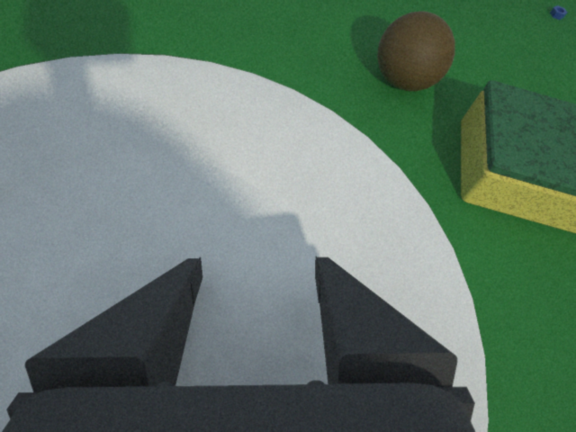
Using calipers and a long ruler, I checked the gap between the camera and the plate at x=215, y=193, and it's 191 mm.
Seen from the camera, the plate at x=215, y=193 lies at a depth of 191 mm.
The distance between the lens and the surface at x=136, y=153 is 195 mm.
